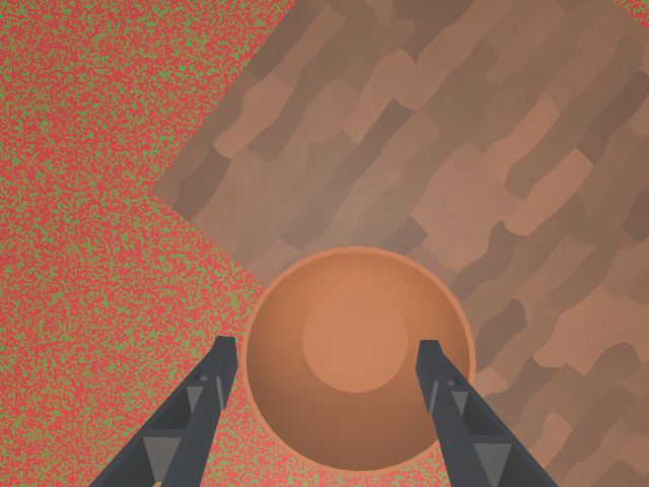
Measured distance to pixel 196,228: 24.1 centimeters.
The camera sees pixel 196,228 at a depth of 24.1 centimeters.
